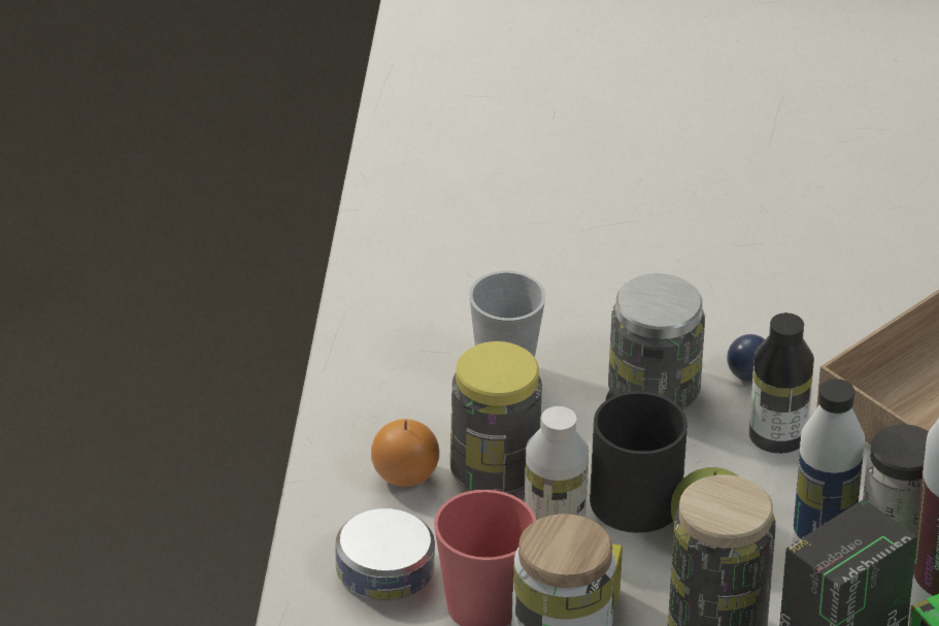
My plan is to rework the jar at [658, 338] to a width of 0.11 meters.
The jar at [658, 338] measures 0.08 meters across.
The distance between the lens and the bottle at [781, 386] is 4.31 meters.
